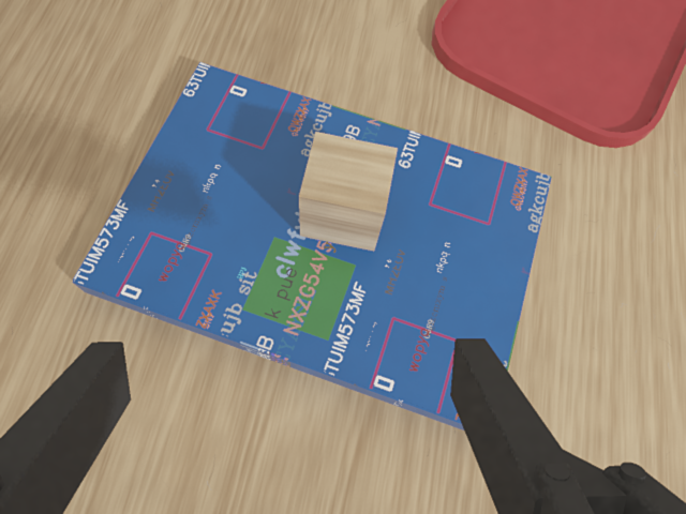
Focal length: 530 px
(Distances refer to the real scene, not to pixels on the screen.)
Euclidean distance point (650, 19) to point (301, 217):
32.6 cm
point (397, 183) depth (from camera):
31.9 cm
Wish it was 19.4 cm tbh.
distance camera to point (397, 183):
31.9 cm
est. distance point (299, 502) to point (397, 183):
18.5 cm
